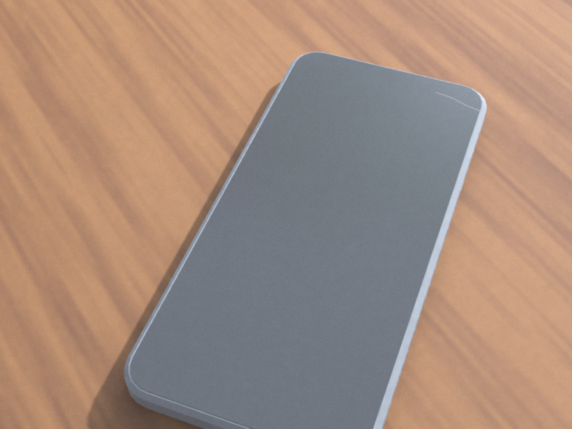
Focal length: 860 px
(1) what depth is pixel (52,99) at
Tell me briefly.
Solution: Estimated at 31.9 cm.
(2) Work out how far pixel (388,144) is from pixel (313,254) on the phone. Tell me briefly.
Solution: About 5.3 cm, straight-line.
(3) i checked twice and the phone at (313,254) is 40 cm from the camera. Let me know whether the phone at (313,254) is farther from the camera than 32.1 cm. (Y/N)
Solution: Y
